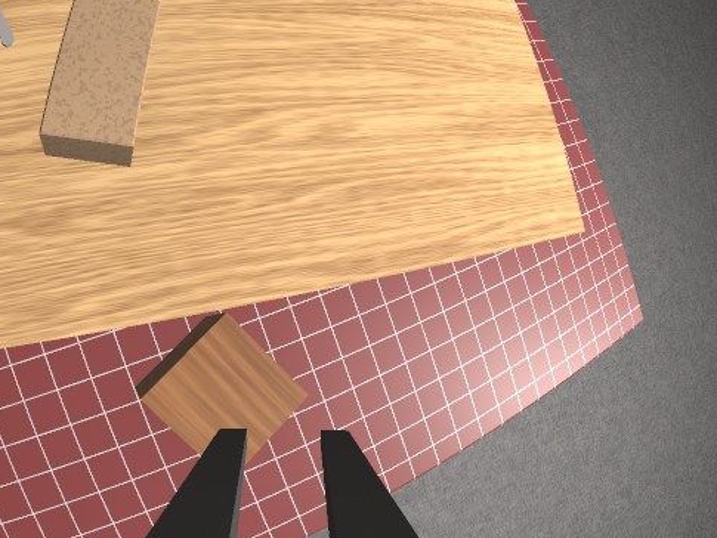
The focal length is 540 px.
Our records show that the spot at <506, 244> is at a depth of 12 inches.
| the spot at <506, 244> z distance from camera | 12 inches |
